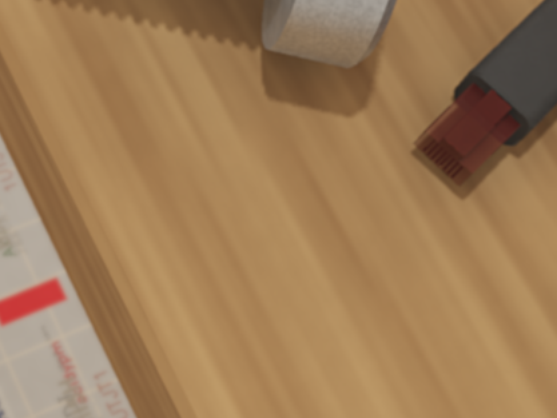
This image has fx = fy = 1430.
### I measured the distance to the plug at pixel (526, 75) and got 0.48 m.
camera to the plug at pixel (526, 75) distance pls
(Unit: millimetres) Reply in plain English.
The stated value is 480 millimetres.

